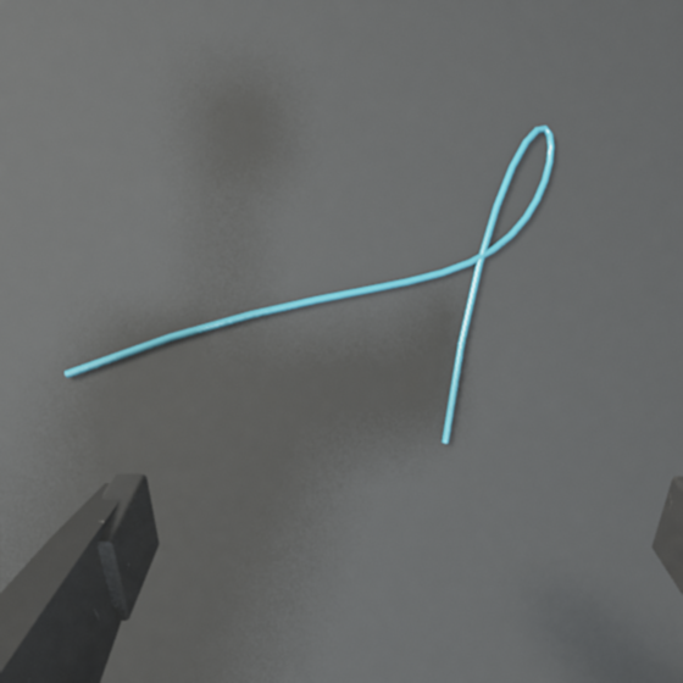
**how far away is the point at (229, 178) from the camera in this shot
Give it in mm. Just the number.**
242

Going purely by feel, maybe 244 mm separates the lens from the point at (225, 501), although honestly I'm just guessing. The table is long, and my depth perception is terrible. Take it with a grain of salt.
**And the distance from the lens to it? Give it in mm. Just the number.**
242

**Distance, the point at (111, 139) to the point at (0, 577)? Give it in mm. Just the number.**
181

